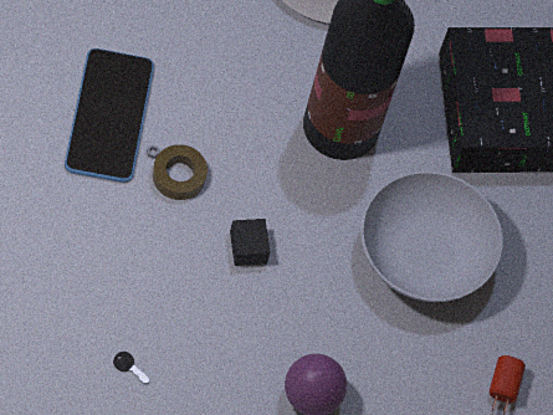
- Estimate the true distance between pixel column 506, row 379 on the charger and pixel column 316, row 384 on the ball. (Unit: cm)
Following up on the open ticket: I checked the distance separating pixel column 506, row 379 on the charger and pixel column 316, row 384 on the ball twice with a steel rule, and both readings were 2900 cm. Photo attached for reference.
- 2900 cm can't be right. It looks like about 22 cm.
